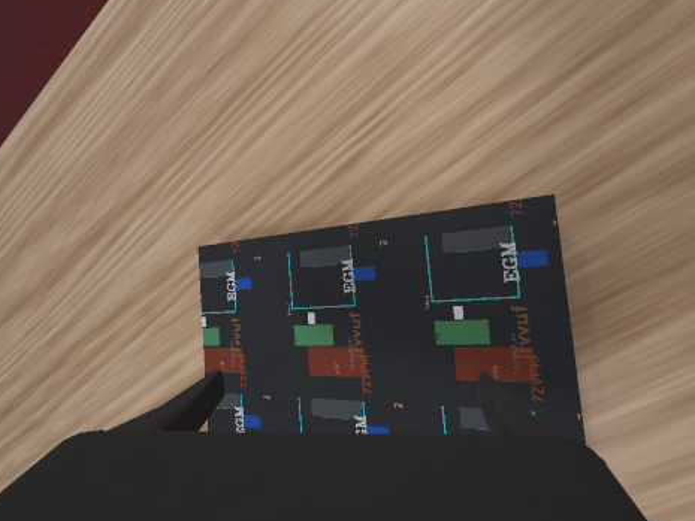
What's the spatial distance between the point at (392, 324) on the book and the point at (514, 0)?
The 3D distance between the point at (392, 324) on the book and the point at (514, 0) comes to 160 millimetres.
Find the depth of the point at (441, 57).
The camera is separated from the point at (441, 57) by 164 millimetres.
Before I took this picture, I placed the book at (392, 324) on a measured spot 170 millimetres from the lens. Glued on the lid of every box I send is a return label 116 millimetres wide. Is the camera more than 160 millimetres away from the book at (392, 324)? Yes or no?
yes
